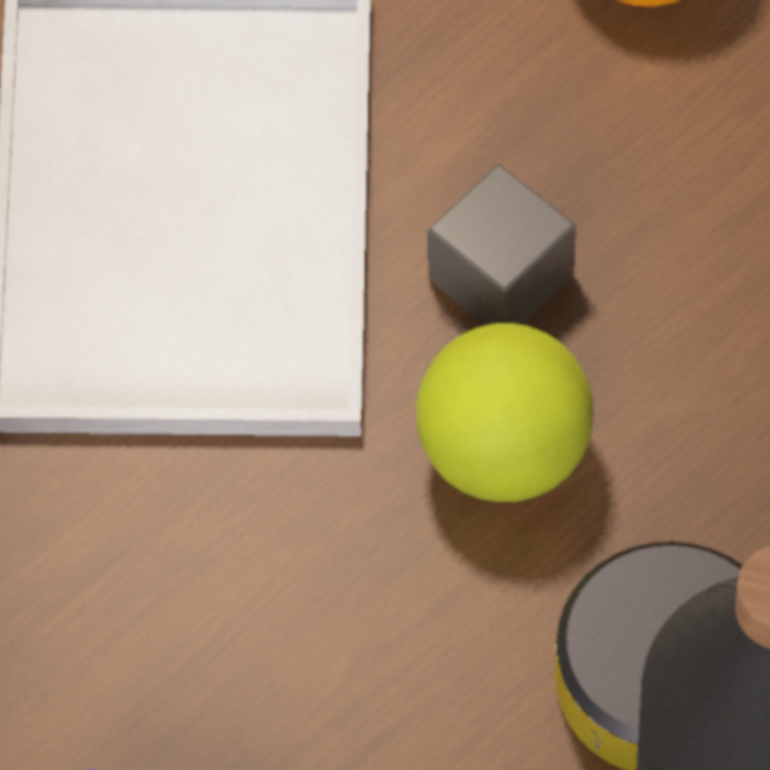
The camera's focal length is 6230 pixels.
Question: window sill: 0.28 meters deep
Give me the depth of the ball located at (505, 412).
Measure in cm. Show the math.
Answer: Physical span: about 6.5 cm
Opposite edges: (417, 412), (593, 412)
Span in pixels = 593 - 417 = 176 px
Distance = focal length * physical span / span in pixels = 6230 * 6.5 / 176 = 230.1 cm
